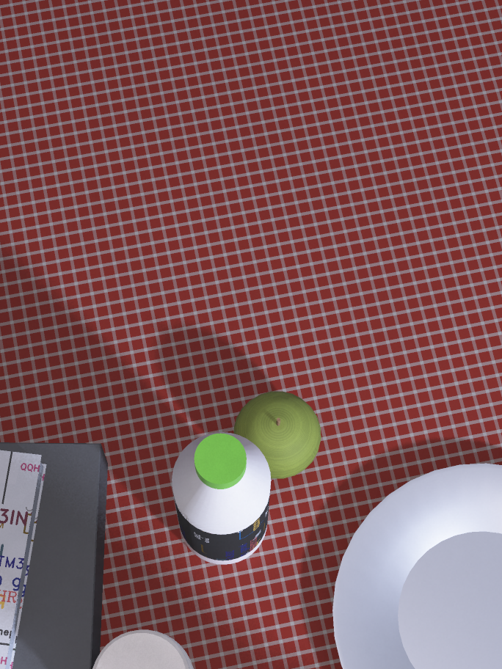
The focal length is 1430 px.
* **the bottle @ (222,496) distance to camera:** 837 millimetres
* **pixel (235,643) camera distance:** 952 millimetres
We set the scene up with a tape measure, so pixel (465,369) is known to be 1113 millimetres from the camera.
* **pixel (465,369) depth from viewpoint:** 1113 millimetres
